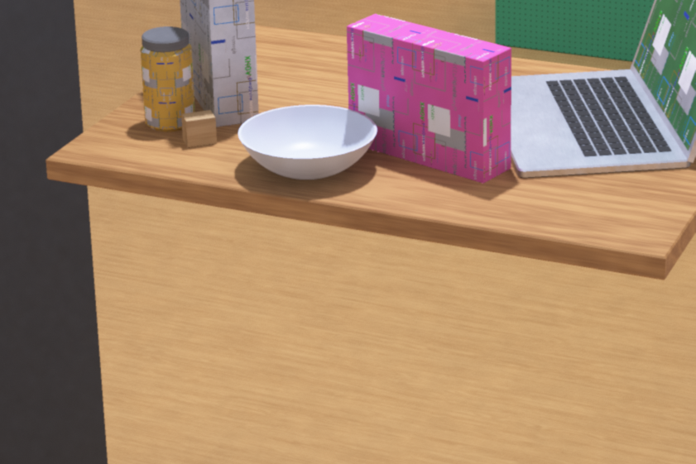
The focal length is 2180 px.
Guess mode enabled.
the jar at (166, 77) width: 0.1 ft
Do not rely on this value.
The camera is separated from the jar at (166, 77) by 9.4 ft.
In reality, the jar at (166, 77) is 0.2 ft wide.
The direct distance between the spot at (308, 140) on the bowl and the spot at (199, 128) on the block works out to 0.5 ft.
